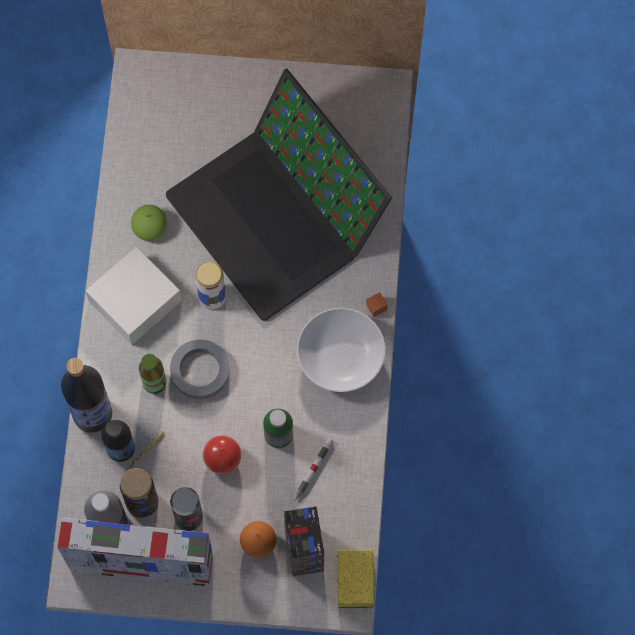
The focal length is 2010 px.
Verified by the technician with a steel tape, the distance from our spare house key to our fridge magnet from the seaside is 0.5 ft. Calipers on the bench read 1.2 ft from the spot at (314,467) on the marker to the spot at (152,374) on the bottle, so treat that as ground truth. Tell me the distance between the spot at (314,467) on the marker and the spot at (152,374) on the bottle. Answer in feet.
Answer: 1.2 ft
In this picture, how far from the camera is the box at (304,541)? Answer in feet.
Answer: 12.2 ft
